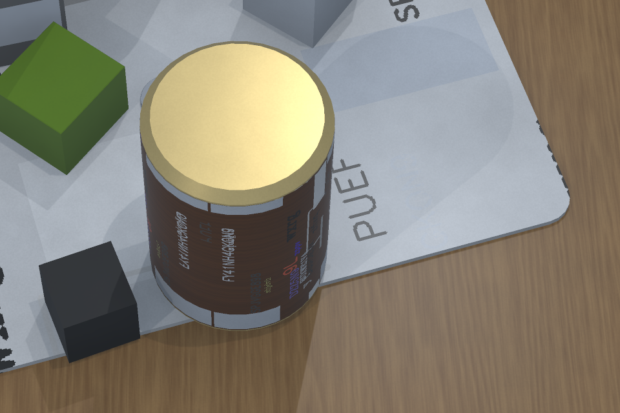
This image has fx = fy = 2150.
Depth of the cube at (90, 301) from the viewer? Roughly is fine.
The cube at (90, 301) sits about 86cm away.
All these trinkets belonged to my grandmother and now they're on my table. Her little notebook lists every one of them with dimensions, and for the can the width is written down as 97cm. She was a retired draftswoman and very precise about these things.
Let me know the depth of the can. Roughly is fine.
79cm, roughly.
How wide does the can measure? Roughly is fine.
That 97cm doesn't fit this picture. I'd estimate 7cm.
